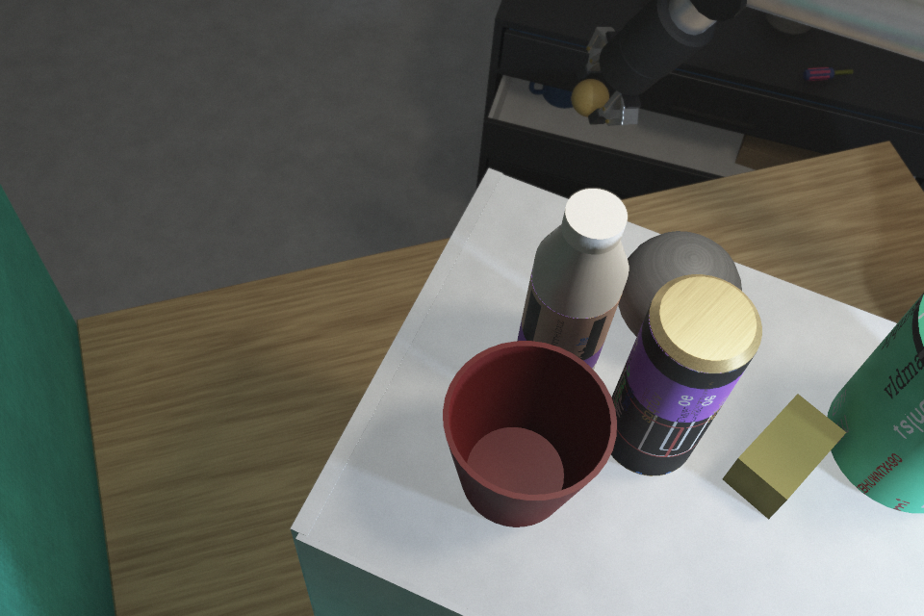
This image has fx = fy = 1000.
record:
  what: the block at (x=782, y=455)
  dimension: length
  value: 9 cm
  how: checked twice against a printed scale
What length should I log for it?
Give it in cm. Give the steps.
True span: about 9.0 cm (as stated)
There's nothing to calculate: the length is 9.0 cm.
